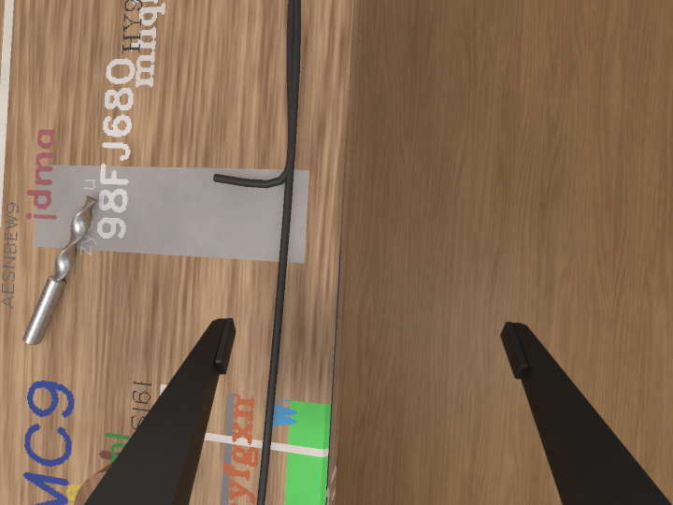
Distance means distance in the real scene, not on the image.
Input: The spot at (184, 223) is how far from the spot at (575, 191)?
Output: Approximately 89.9 centimetres.
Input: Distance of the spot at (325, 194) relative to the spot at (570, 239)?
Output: Approximately 85.5 centimetres.
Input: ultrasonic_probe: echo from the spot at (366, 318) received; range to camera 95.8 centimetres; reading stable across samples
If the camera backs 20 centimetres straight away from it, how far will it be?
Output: 115.8 centimetres.
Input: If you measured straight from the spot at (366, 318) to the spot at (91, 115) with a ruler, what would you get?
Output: Approximately 80.4 centimetres.
